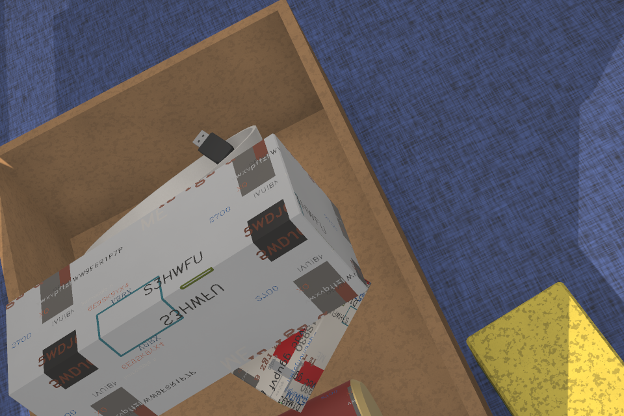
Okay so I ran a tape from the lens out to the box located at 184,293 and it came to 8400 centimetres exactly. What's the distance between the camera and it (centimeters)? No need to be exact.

That 8400 centimetres doesn't fit this picture. I'd estimate 67 centimetres.

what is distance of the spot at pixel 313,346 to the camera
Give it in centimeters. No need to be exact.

72 centimetres

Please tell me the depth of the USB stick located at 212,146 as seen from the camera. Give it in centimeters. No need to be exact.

88 centimetres

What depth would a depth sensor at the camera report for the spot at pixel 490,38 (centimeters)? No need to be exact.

94 centimetres

